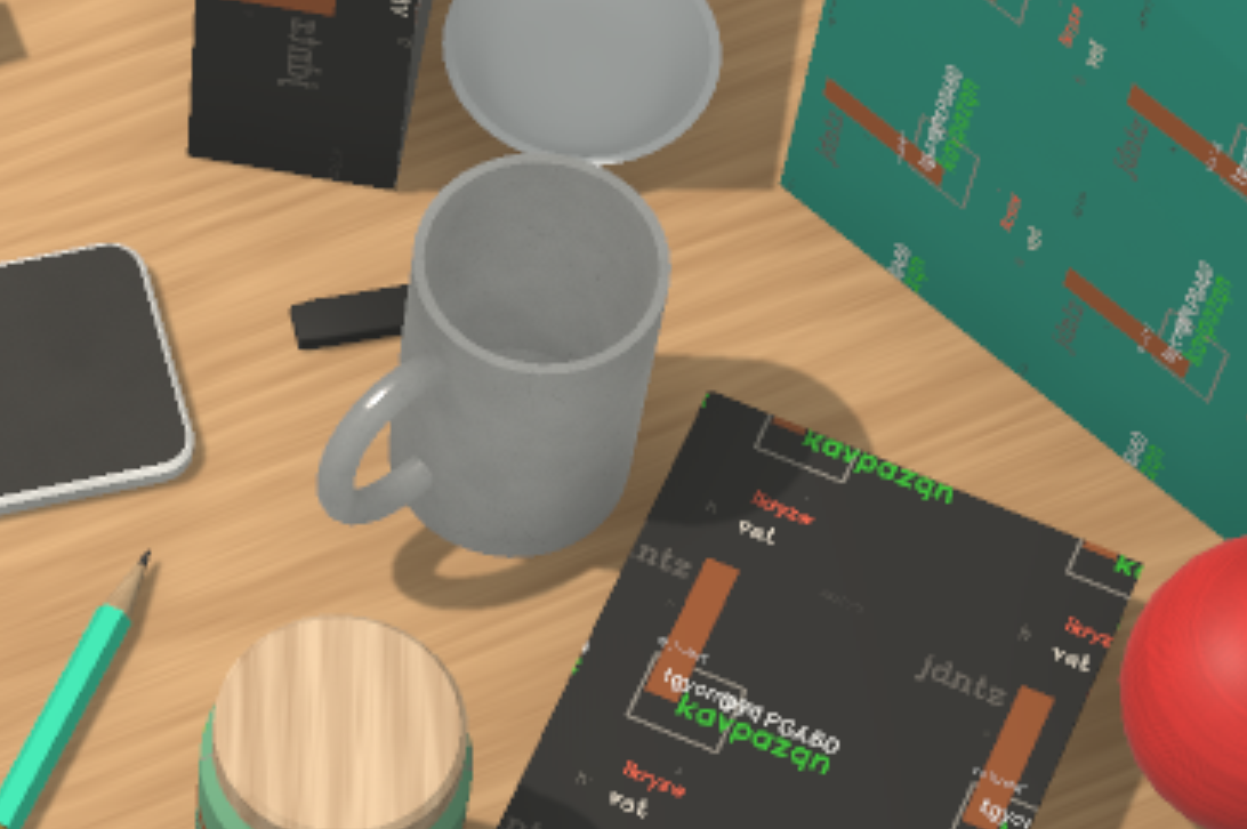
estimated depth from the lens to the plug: 1.42 meters
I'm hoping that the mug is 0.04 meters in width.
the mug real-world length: 0.11 meters
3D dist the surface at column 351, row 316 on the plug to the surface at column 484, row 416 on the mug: 0.1 meters
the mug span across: 0.06 meters
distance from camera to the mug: 1.34 meters
